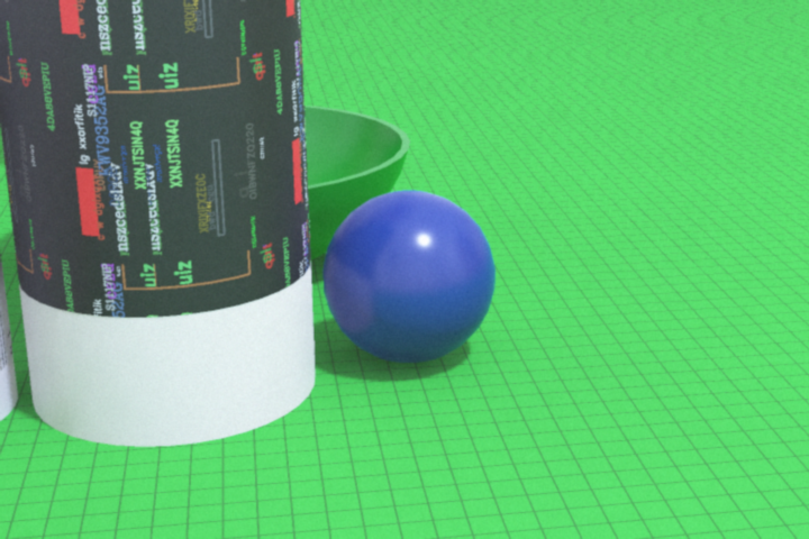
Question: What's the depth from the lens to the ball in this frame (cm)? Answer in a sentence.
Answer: The z-distance from the camera to the ball is 40.9 cm.

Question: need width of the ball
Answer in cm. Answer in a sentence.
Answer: The ball has a width of 5.5 cm.

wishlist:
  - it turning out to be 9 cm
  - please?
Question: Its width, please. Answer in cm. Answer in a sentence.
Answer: The width across the ball works out to 5.5 cm.

